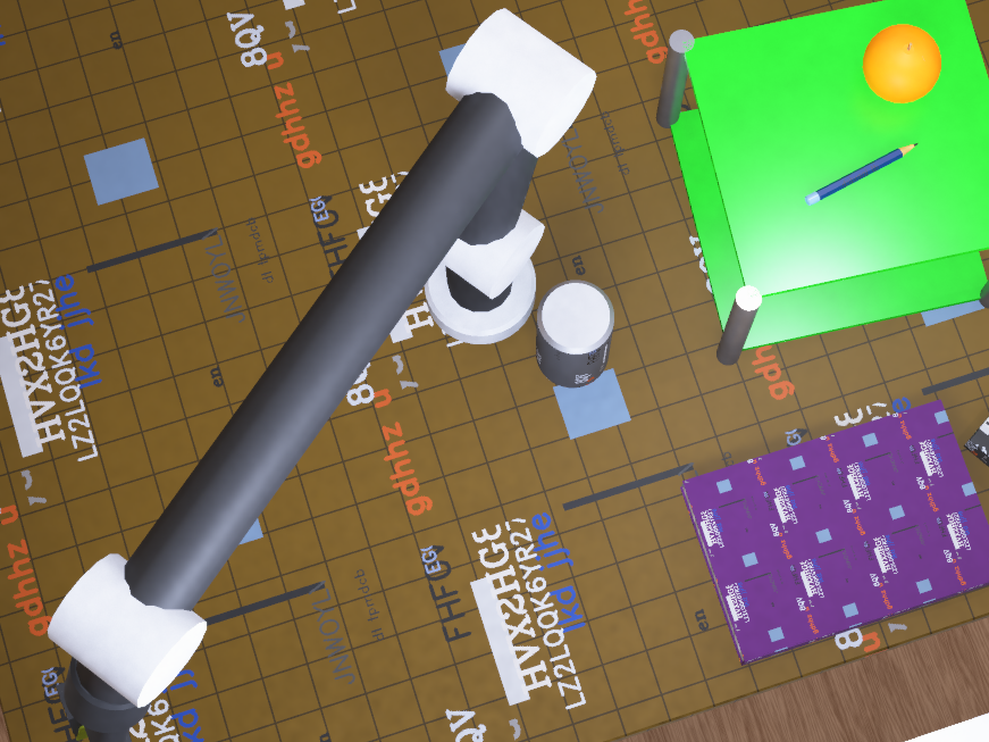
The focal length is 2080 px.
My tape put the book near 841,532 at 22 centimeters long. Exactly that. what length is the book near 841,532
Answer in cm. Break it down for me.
Real span ≈ 22.0 cm (from the question)
No estimate is needed, so the answer is 22.0 cm.
